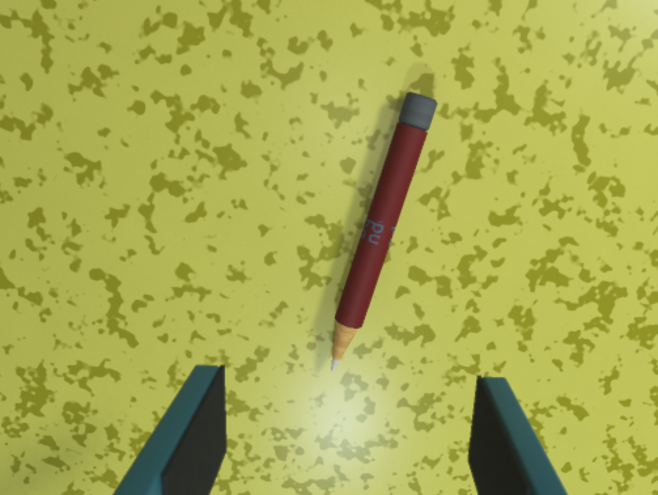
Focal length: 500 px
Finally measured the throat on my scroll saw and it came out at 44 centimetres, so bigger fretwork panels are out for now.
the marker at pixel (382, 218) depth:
21 centimetres
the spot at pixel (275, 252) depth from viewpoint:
23 centimetres
